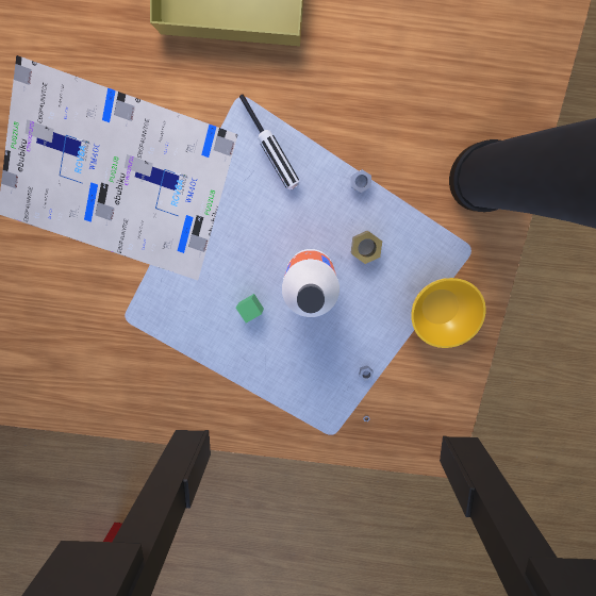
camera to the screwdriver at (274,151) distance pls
About 48.9 cm from the camera.

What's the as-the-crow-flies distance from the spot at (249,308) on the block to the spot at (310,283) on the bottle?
That's roughly 14.7 cm.

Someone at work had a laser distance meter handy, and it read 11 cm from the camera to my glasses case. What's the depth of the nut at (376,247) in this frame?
It's 51.9 cm away.

